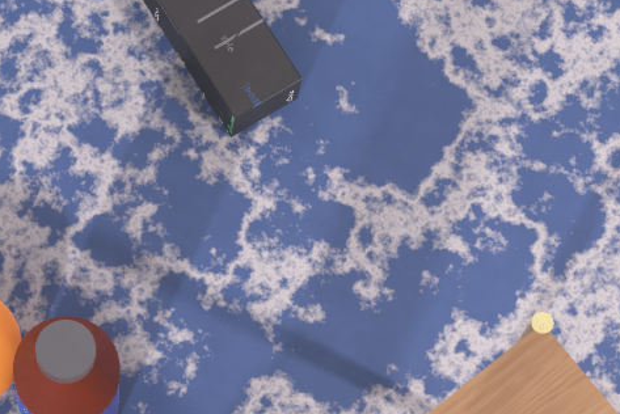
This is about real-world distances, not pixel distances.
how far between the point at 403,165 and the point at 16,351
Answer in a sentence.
My estimate is 0.27 metres.
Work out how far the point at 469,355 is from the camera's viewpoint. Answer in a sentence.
It's 1.7 metres away.
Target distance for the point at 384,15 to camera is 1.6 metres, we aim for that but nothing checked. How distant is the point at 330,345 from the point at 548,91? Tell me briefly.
Around 0.19 metres, point to point.
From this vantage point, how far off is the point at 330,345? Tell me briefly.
About 1.7 metres.
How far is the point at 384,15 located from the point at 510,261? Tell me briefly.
0.16 metres
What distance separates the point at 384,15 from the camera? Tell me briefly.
Depth: 1.75 metres.
